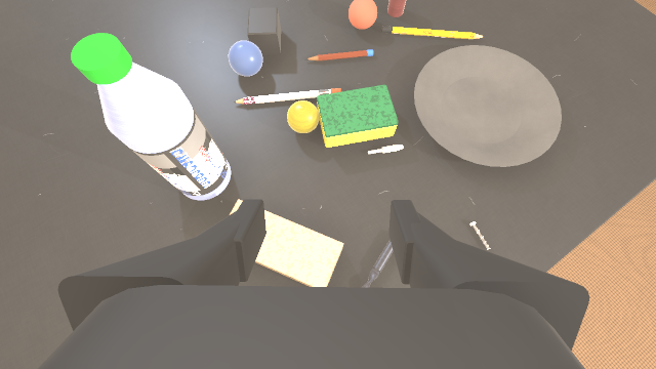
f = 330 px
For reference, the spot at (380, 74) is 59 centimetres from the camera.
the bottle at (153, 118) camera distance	32.2 centimetres
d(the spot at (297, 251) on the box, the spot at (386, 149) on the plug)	21.5 centimetres
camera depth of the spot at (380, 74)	59 centimetres
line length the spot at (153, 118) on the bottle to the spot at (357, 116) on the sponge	28.8 centimetres
